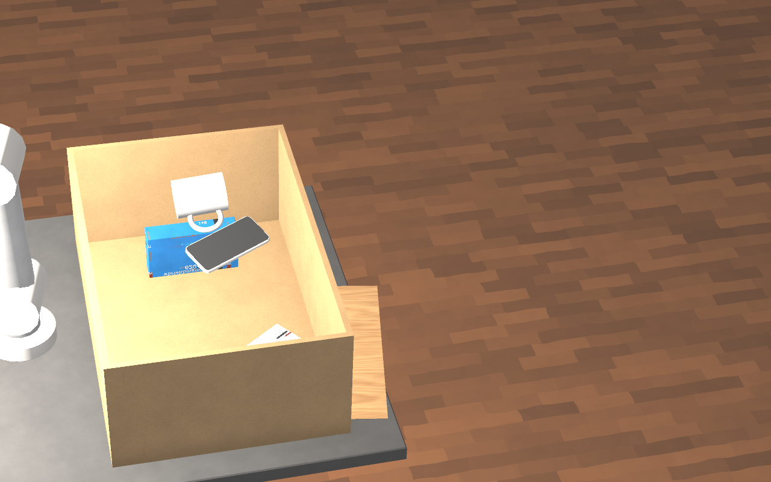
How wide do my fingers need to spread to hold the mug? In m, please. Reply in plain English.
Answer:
For the mug, the width is 0.1m.
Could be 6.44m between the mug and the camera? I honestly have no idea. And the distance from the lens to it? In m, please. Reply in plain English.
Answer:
The distance between the lens and the mug is 3.15m.
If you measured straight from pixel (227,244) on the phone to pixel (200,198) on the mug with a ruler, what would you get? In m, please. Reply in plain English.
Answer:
The 3D distance between pixel (227,244) on the phone and pixel (200,198) on the mug comes to 0.1m.
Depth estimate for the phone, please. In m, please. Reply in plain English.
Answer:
The camera depth at the phone is 3.14m.
